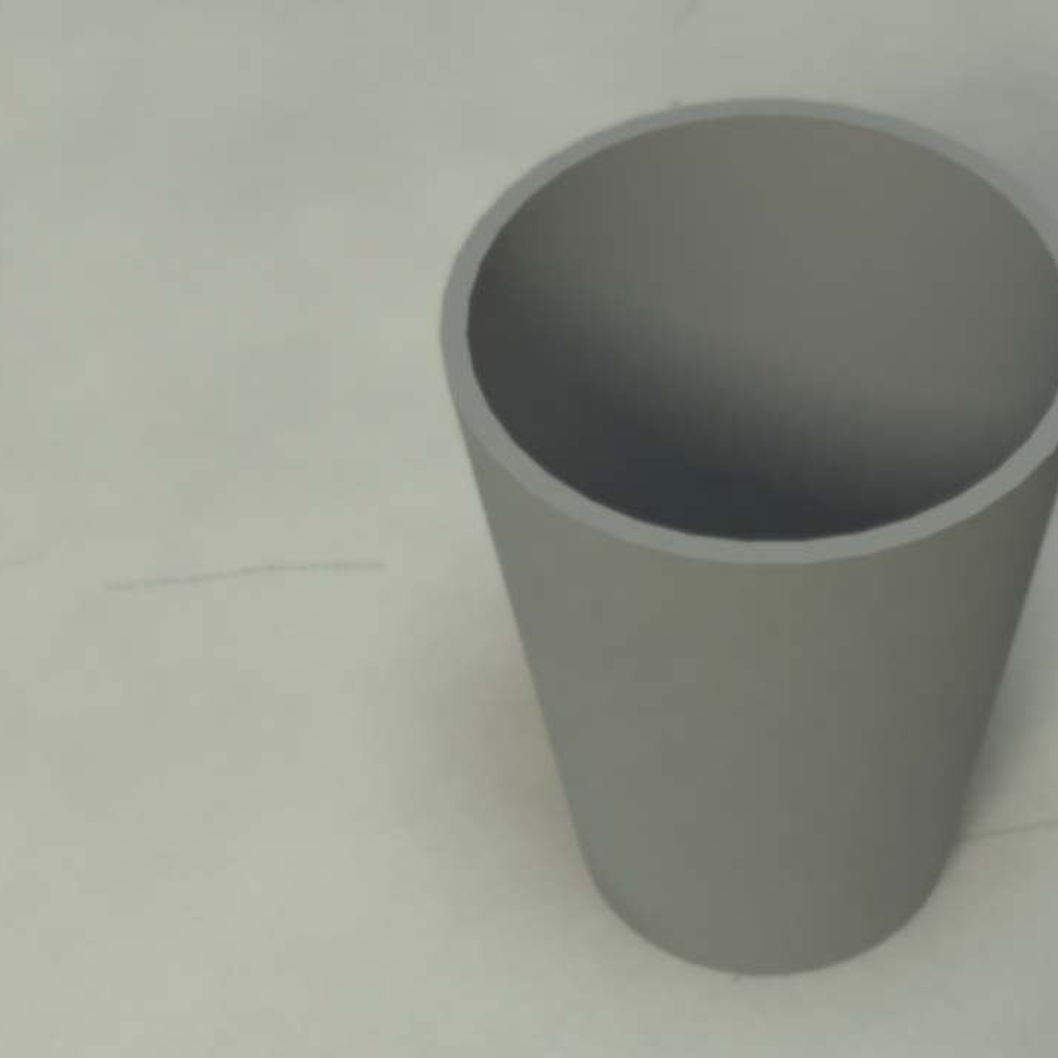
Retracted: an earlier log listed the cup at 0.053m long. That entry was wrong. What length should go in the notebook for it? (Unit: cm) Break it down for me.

Depth ≈ 36.0 cm
Endpoints: (601, 893), (836, 105)
Size in the image = √((836 − 601)² + (893 − 105)²) = 822 px
Focal length ≈ 2890 px
Actual size = depth × size in the image ÷ focal length = 36.0 × 822 ÷ 2890 = 10.2 cm
